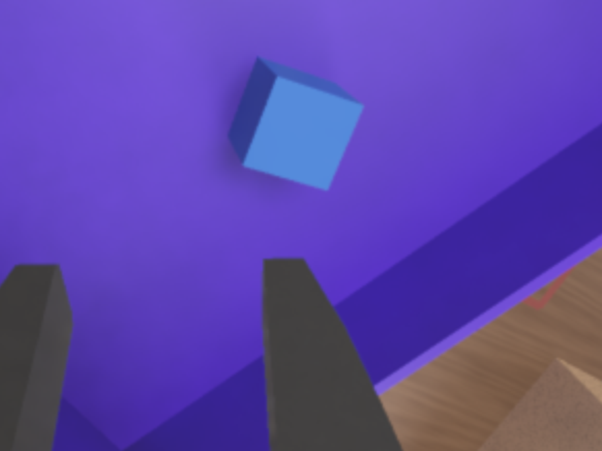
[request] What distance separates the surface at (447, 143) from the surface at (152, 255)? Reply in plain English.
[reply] ~111 mm
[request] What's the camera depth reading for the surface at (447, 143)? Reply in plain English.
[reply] It's 251 mm away.
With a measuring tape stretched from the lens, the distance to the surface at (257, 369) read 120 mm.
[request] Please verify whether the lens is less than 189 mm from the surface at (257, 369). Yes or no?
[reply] yes
